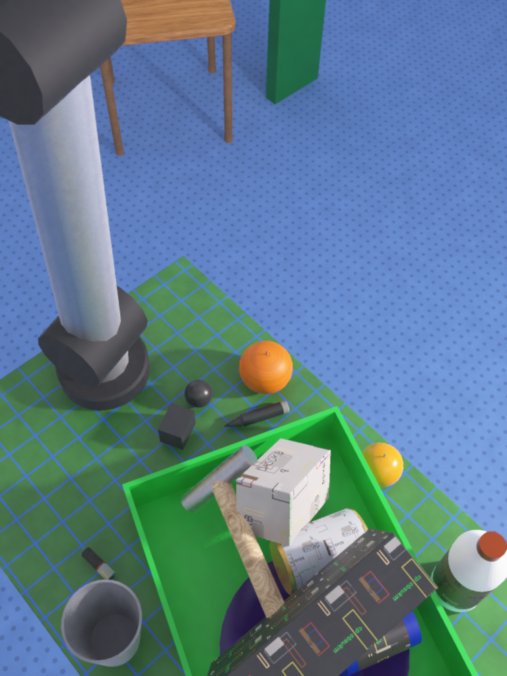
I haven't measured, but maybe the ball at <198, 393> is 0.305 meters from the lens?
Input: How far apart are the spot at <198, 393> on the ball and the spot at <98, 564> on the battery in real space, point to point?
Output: roughly 0.262 meters
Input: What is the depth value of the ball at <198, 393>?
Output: roughly 1.064 meters
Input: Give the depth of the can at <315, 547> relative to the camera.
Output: roughly 0.887 meters
